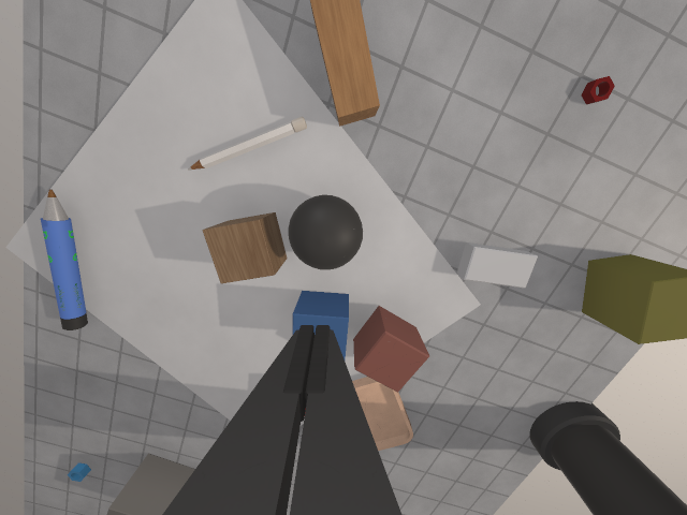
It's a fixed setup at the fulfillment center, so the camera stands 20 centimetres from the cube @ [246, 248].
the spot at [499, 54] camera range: 20 centimetres
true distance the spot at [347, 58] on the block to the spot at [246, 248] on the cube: 15 centimetres
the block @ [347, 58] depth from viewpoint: 17 centimetres
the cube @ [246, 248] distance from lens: 20 centimetres
